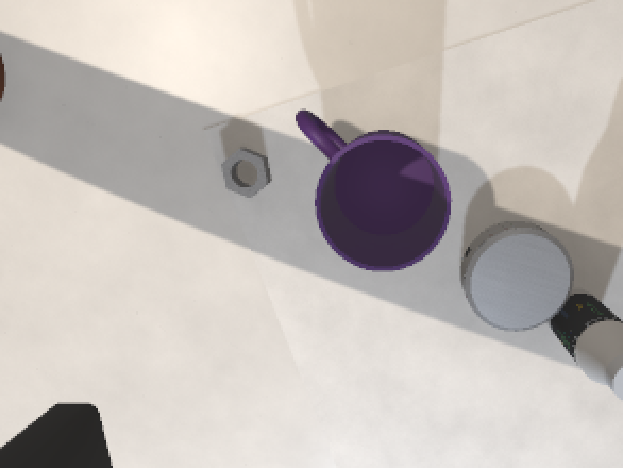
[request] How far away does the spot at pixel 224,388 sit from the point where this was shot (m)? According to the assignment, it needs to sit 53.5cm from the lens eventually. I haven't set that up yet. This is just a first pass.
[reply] 0.484 m.
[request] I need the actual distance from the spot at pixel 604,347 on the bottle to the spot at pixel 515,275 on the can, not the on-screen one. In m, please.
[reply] 0.087 m.
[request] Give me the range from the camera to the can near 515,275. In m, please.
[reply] 0.389 m.
